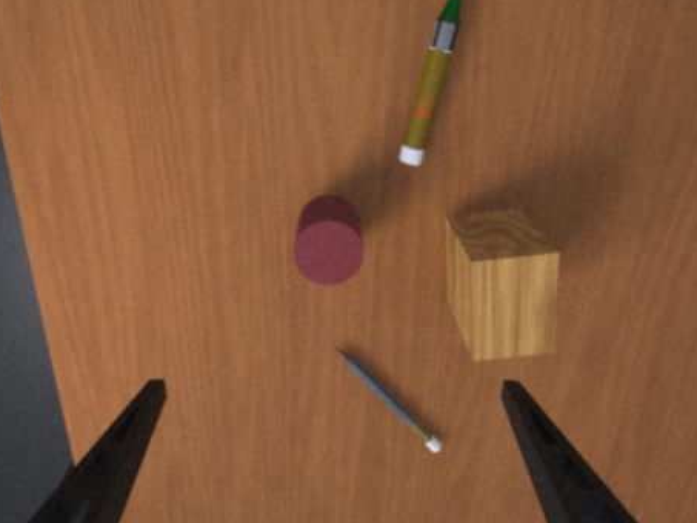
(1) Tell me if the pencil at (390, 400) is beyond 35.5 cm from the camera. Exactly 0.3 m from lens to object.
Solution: No
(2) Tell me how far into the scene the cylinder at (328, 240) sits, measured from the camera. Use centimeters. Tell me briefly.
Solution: The depth of the cylinder at (328, 240) is 22.8 cm.
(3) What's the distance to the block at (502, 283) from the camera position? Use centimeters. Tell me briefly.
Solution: The block at (502, 283) has a depth from the camera of 21.9 cm.
